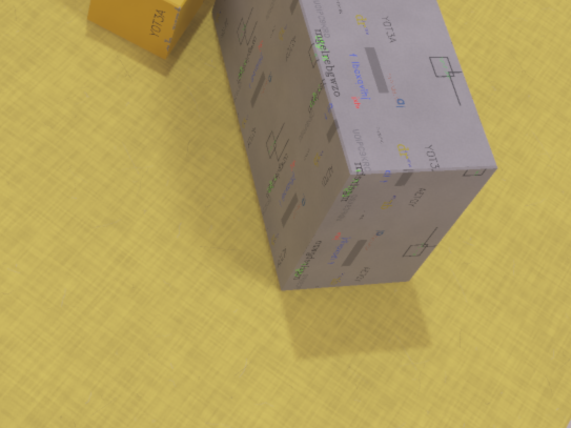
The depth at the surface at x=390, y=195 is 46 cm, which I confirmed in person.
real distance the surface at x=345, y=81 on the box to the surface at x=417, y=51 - 4 cm.
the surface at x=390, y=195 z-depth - 46 cm.
